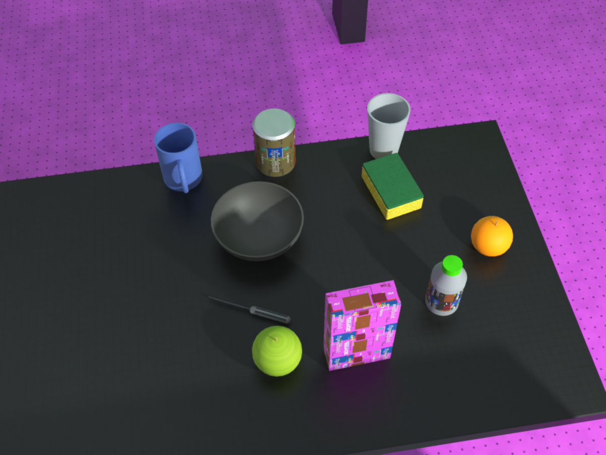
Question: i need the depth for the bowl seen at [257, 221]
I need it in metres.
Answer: about 1.352 m

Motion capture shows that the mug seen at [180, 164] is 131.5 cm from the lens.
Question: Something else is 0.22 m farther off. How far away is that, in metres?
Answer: 1.535 m

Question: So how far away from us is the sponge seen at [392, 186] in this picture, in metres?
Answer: about 1.353 m

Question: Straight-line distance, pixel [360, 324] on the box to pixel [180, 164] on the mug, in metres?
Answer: about 0.445 m

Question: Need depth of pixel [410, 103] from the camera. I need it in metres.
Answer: about 2.426 m

